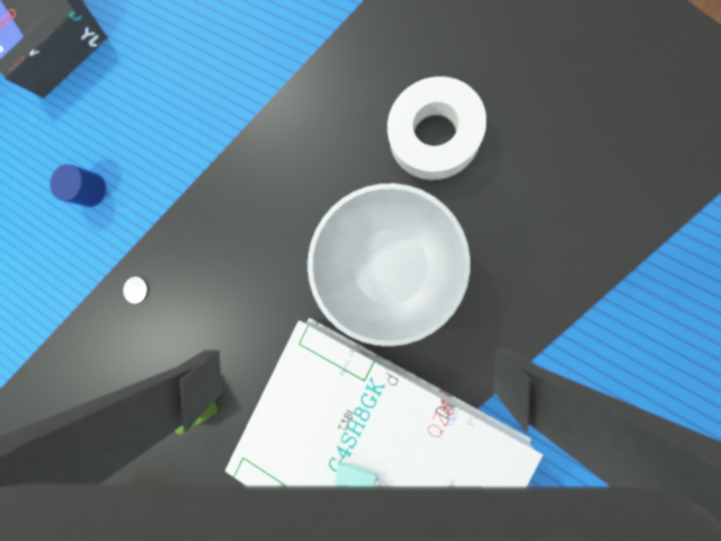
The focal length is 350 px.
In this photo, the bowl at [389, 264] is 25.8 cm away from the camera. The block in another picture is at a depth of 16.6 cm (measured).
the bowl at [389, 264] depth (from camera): 25.8 cm
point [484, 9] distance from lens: 25.9 cm
